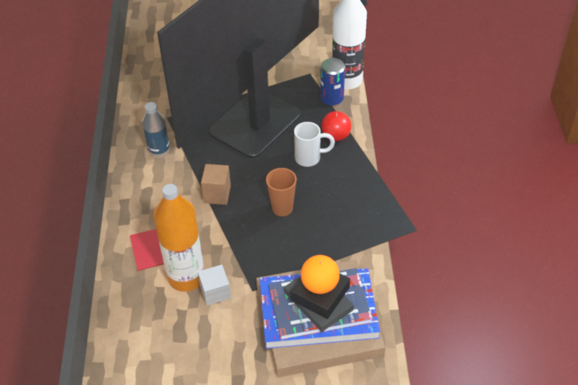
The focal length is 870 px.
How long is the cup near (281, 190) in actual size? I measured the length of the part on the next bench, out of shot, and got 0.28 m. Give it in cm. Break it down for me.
Distance ≈ 211.1 cm
Edges: (281, 168), (281, 216)
Size in pixels = 216 − 168 = 48 px
True size = distance × size in pixels / focal length = 211.1 × 48 / 870 = 11.6 cm
